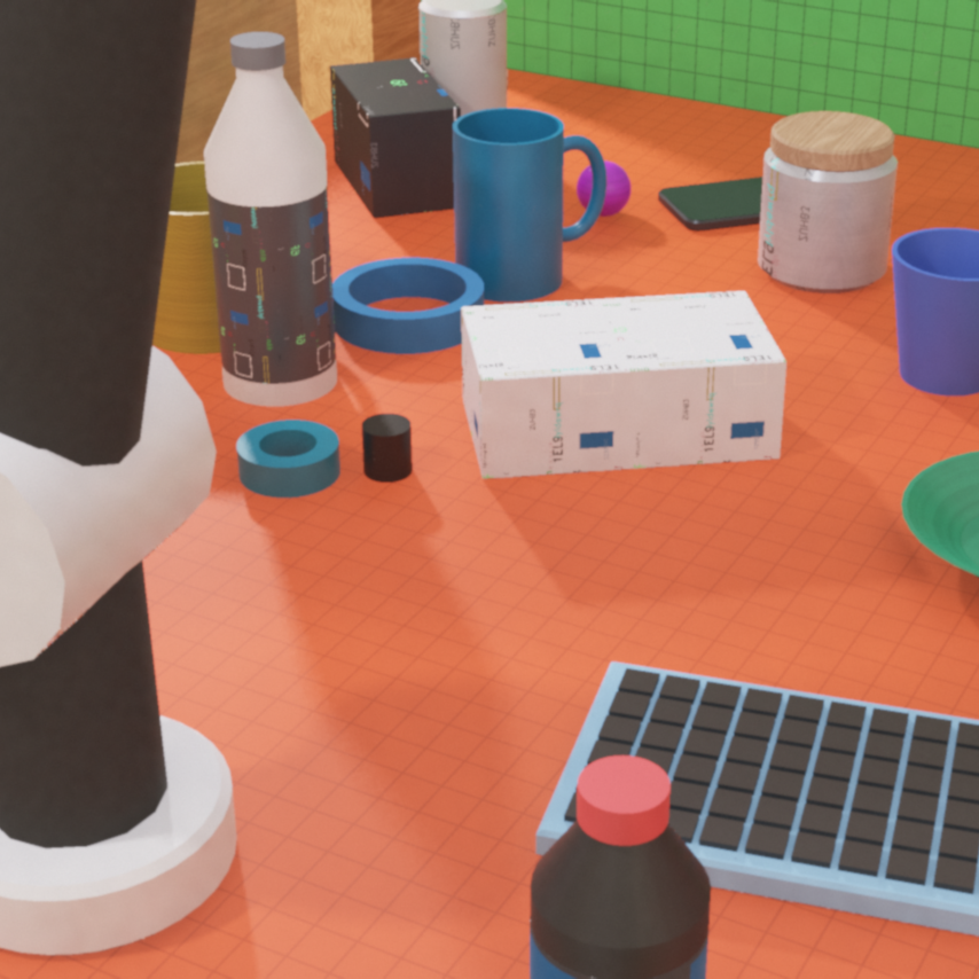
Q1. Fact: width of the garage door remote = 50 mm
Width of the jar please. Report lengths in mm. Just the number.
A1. 85

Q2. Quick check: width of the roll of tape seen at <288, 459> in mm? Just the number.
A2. 55

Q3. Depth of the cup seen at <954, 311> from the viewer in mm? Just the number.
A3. 1157

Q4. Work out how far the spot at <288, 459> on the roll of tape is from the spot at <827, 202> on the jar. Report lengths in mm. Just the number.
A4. 420

